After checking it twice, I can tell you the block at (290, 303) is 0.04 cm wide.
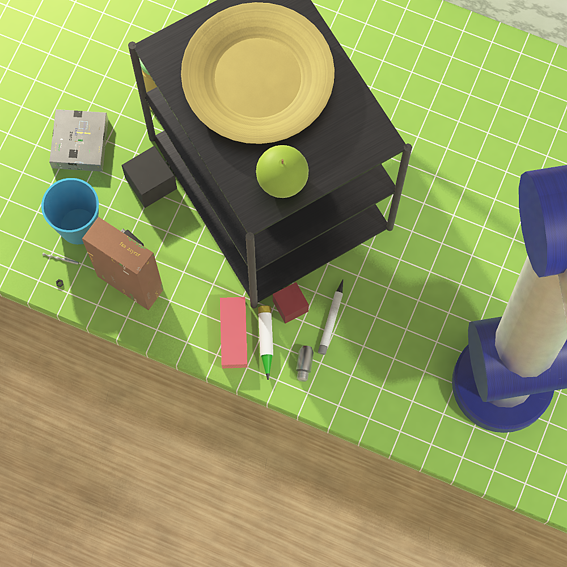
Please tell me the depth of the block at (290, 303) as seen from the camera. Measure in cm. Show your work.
0.04 cm can't be right, so I'll go by the picture.
Physical size ~ 4.2 cm
Opposite edges: (277, 309), (303, 296)
Size in pixels = sqrt((303 - 277)**2 + (309 - 296)**2) = 29 px
Focal length ~ 1490 px
Depth = focal length * physical size / size in pixels = 1490 * 4.2 / 29 = 215.8 cm
